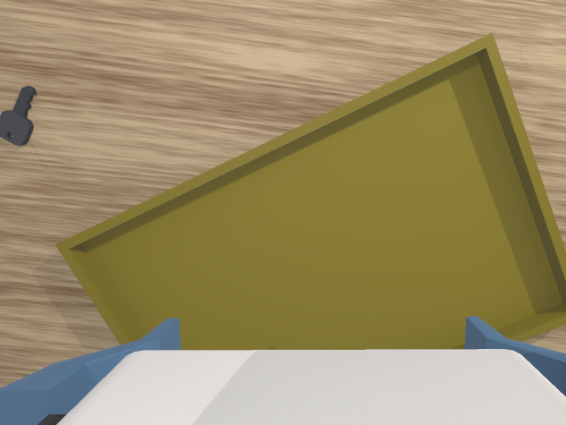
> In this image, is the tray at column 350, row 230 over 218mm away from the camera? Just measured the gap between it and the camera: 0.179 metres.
No.
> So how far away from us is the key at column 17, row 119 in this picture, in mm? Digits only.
184
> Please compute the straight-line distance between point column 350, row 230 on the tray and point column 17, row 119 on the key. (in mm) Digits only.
175
